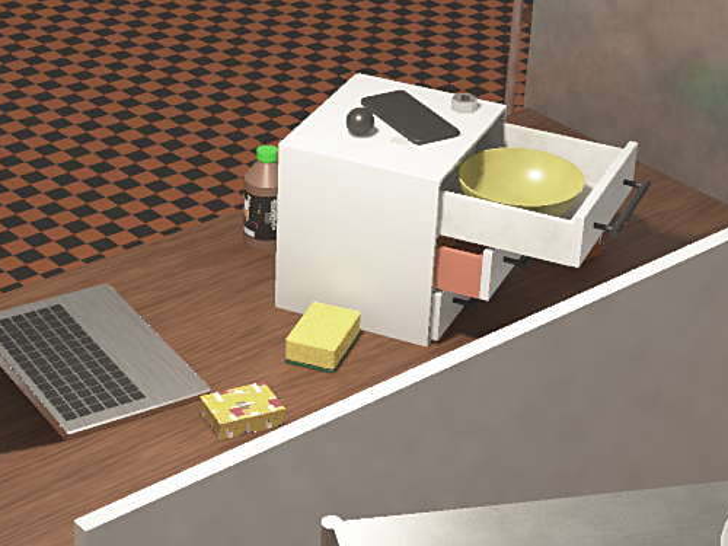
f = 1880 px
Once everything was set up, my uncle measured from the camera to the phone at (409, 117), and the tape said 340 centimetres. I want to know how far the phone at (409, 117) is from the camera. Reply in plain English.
Depth: 340 centimetres.
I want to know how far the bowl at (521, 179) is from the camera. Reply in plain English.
Depth: 341 centimetres.
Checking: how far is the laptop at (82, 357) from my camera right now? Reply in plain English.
Depth: 326 centimetres.
